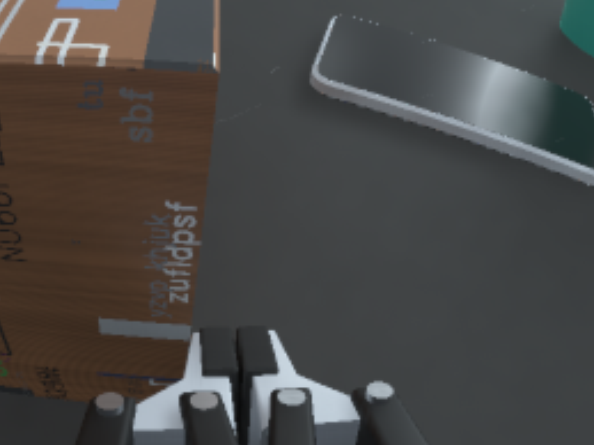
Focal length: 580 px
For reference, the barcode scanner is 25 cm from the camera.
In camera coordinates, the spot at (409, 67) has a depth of 26 cm.
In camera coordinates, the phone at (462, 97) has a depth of 25 cm.
